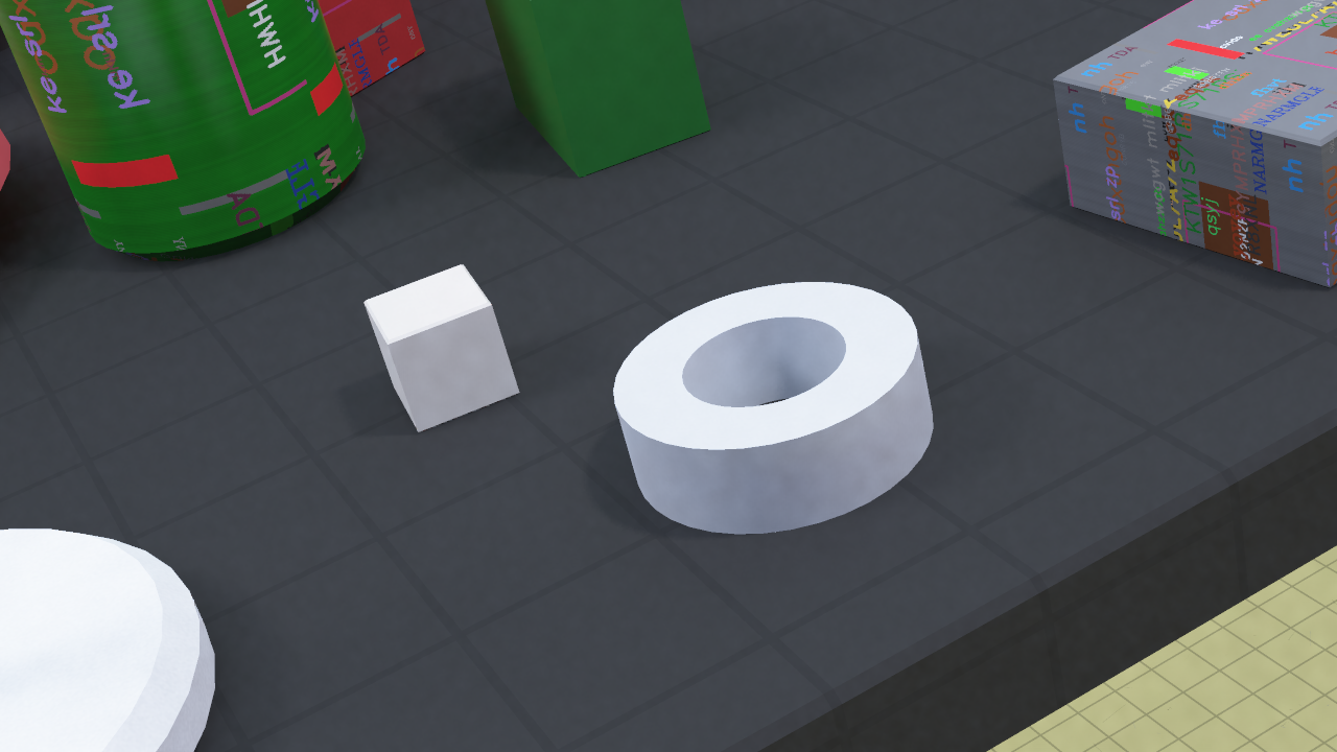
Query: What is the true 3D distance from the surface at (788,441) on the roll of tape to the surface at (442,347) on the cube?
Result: 9.5 cm
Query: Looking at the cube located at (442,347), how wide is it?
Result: 2.5 cm
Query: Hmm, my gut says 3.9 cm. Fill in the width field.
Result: 2.5 cm
